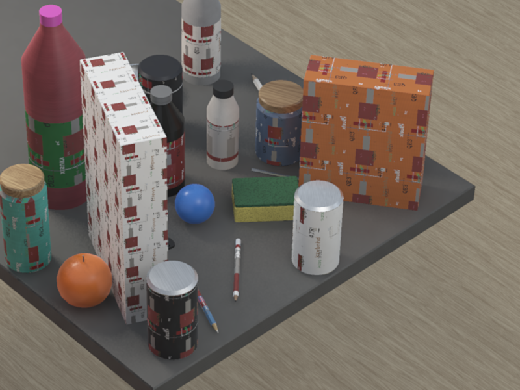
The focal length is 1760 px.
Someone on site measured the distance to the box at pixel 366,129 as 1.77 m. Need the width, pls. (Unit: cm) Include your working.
Distance = 177.0 cm (your figure)
Endpoints: (302, 125), (426, 140)
Apparent size = sqrt((426 - 302)^2 + (140 - 125)^2) = 125 px
Actual size = distance * apparent size / focal length = 177.0 * 125 / 1760 = 12.6 cm
